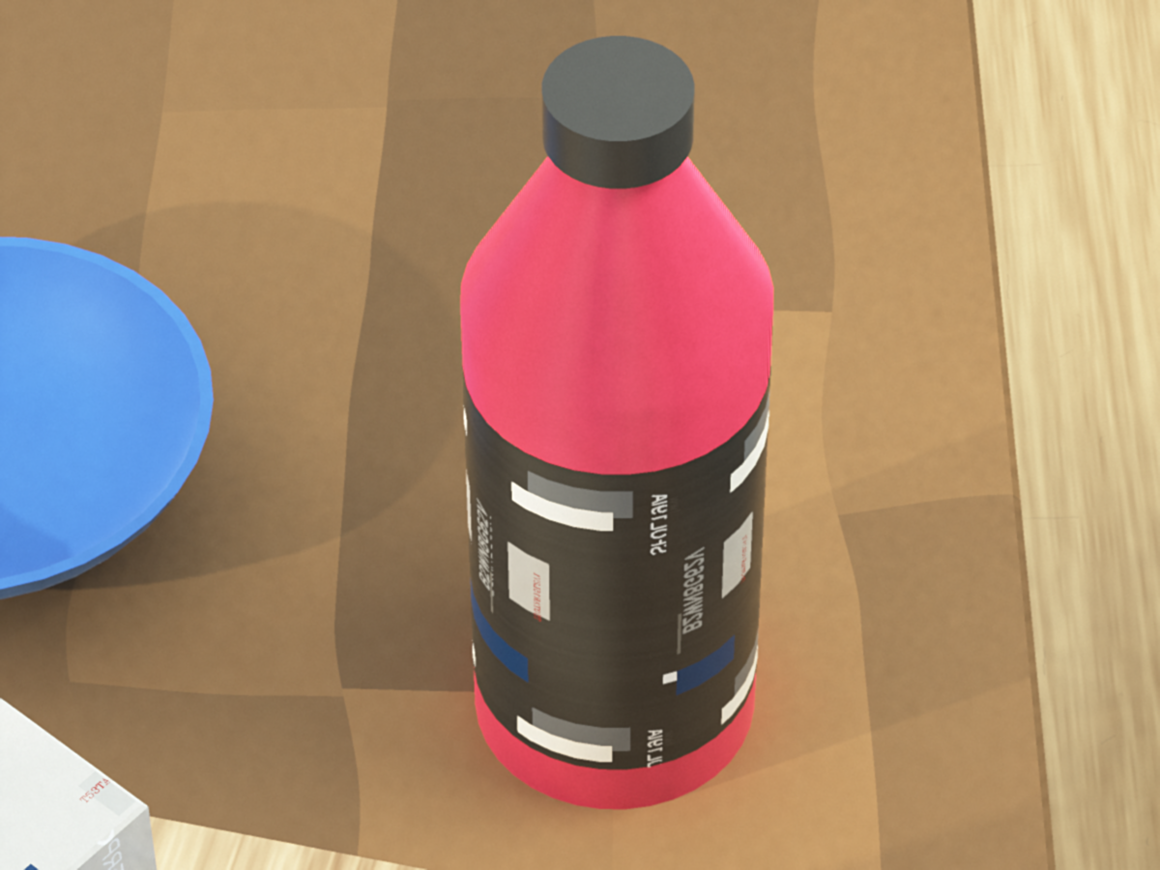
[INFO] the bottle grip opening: 2.5 inches
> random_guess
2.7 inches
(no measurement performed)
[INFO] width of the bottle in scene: 2.5 inches
